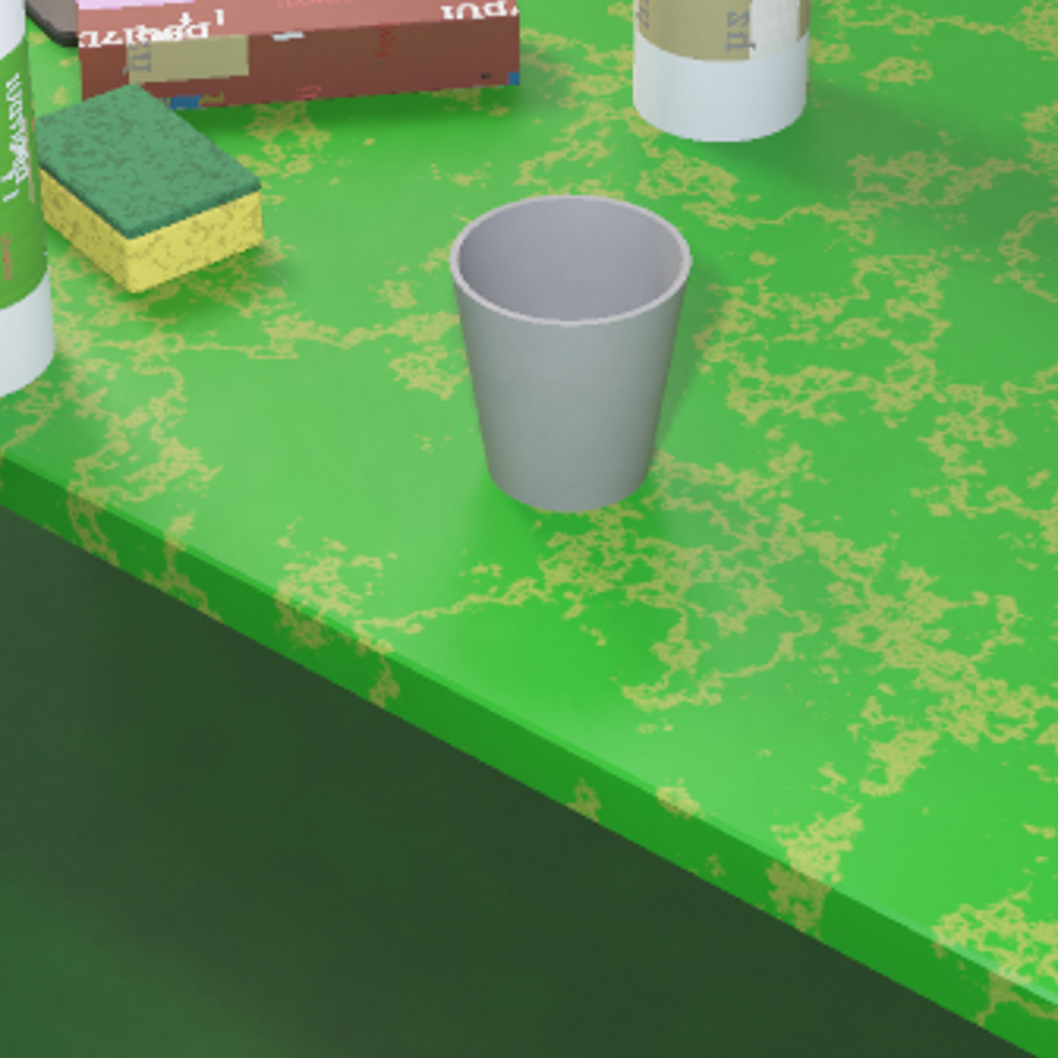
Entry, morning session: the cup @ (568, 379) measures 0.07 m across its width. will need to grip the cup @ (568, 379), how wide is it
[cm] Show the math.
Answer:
Real span ≈ 7.0 cm (as stated)
There's nothing to calculate: the width is 7.0 cm.
